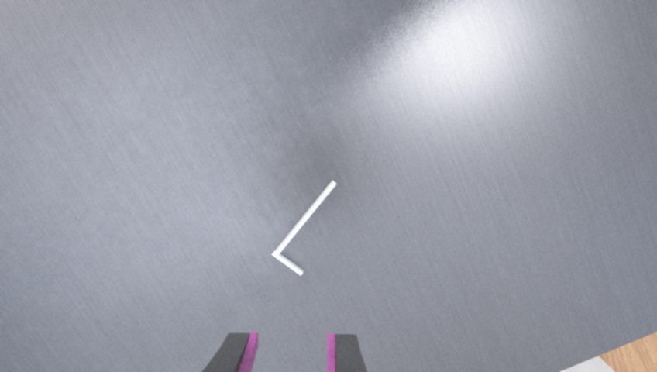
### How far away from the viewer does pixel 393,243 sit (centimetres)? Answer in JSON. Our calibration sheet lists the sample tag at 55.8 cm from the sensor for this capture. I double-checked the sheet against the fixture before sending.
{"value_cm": 24.8}

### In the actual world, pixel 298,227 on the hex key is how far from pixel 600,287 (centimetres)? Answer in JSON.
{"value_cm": 18.7}

